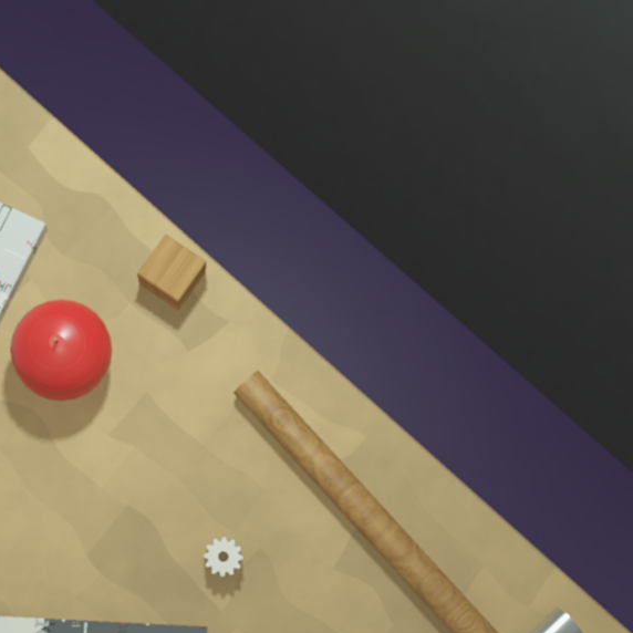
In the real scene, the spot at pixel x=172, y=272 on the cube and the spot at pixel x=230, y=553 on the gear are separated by 0.205 m, point to point.
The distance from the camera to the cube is 0.985 m.
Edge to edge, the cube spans 0.04 m.
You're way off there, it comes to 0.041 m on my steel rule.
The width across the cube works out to 0.041 m.
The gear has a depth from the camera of 0.988 m.
